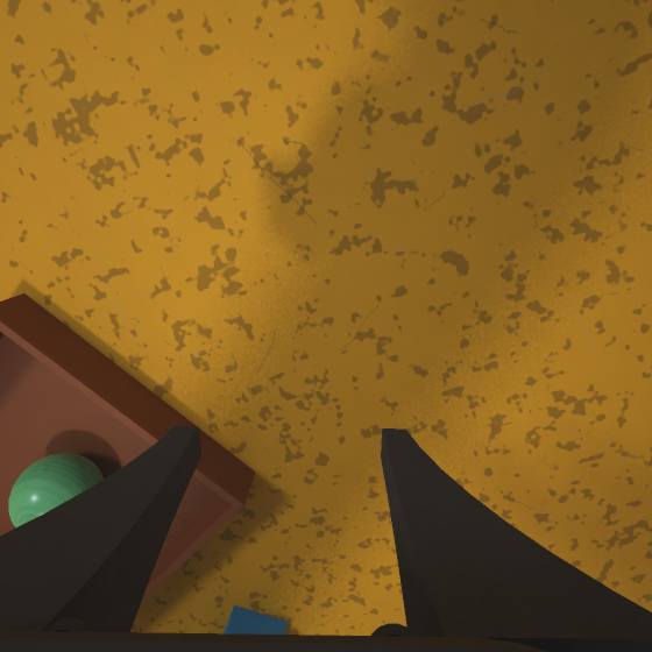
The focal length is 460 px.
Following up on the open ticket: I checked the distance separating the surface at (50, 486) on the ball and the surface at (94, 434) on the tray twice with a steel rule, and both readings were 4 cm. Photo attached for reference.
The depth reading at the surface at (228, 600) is 32 cm.
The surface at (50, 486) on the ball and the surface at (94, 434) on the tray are 4 cm apart.
